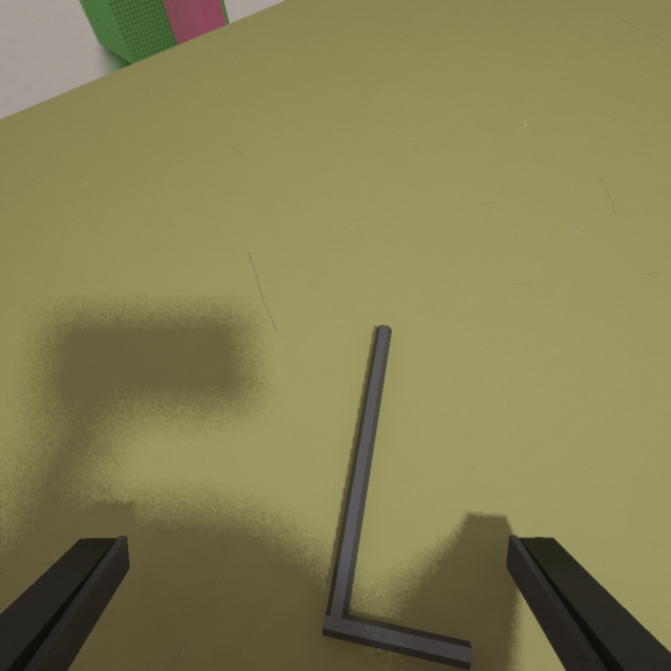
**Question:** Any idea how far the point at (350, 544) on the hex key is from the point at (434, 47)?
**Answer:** About 0.25 metres.

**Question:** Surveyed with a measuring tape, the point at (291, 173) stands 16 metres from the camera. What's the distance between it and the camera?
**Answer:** 16 metres can't be right. It looks like about 0.183 metres.

